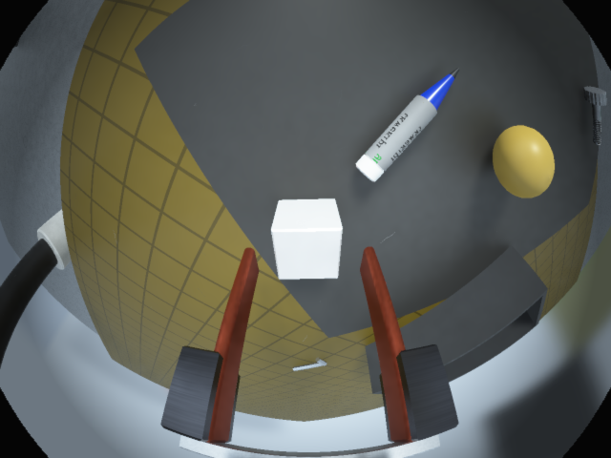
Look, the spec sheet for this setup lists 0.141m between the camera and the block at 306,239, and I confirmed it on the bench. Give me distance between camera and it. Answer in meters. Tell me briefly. Measured from the camera, the block at 306,239 is 0.141m away.
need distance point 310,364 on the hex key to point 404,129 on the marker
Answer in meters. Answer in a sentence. A straight line from point 310,364 on the hex key to point 404,129 on the marker would be 0.418m long.
